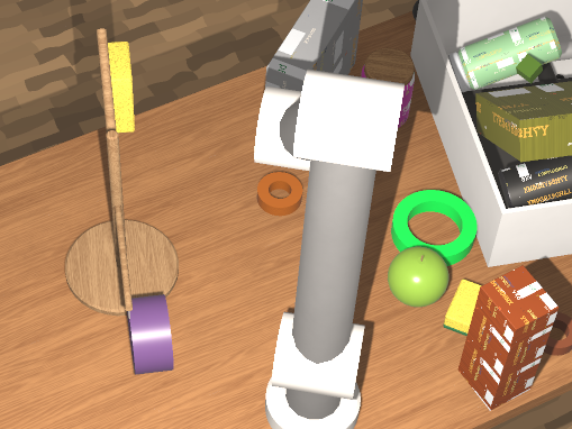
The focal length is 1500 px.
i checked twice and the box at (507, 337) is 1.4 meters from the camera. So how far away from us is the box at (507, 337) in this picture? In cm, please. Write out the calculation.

Depth = 140.0 cm, as given
There's nothing to calculate: the depth is 140.0 cm.
